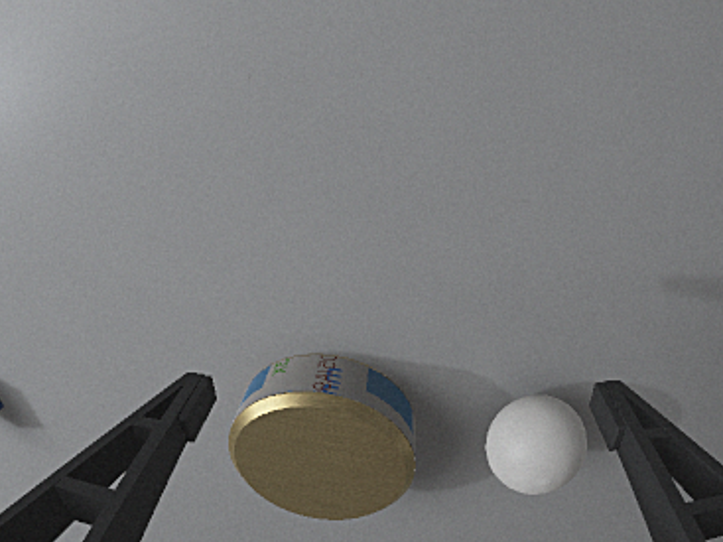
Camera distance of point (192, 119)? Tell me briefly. The distance from the camera to point (192, 119) is 17.8 centimetres.
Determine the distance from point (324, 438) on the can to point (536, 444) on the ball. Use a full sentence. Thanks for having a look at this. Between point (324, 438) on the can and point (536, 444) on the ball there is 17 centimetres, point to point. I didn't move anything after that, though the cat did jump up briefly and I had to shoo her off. A string stretched from point (324, 438) on the can to point (536, 444) on the ball would measure 17 centimetres.
